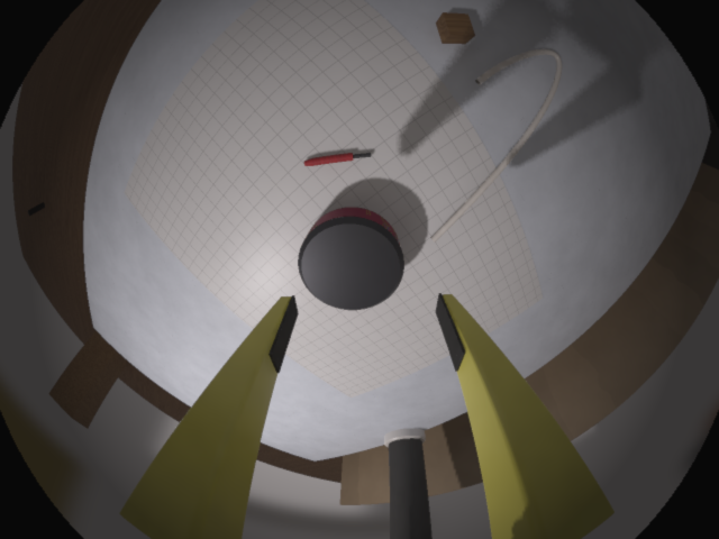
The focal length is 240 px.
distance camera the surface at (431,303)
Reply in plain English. About 24.3 cm from the camera.
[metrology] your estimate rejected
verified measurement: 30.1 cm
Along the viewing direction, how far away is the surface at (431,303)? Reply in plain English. Depth: 30.1 cm.
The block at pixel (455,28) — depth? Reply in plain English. It's 12.3 cm away.
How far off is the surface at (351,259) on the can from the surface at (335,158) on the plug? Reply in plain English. I get 9.7 cm.
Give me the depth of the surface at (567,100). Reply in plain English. That's 15.6 cm.
